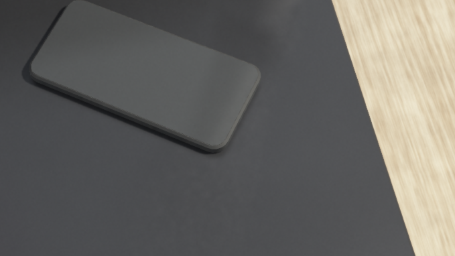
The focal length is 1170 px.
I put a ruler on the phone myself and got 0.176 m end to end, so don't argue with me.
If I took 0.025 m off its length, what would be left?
0.151 m
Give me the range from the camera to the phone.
~0.941 m
